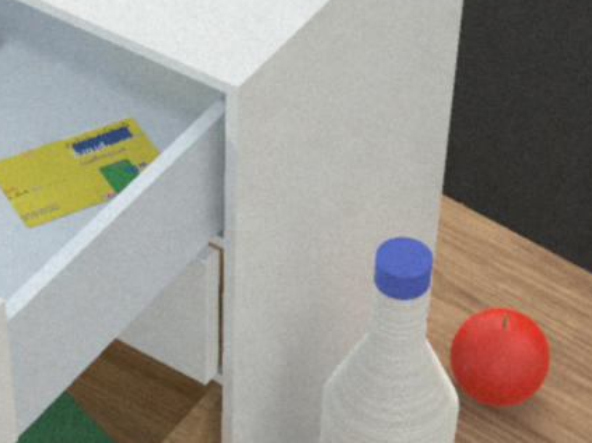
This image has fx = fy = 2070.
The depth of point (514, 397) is 138.4 cm.
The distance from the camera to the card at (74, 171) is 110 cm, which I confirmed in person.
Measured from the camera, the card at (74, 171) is 110 cm away.
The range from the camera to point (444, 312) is 149.2 cm.
